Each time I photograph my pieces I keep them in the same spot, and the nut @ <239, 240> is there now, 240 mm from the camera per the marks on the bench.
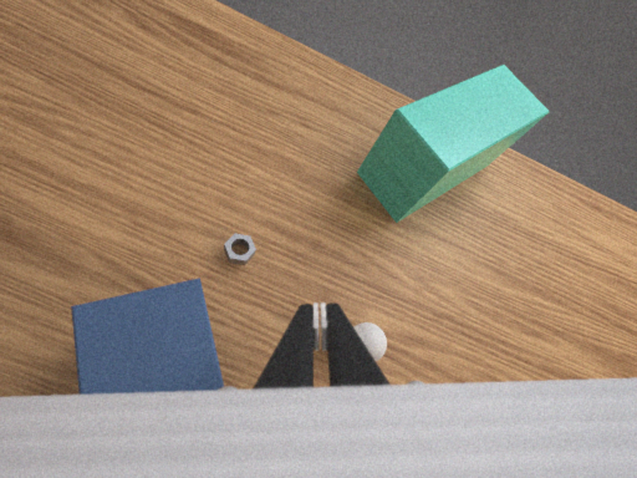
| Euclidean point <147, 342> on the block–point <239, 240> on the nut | 100 mm |
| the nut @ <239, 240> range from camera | 240 mm |
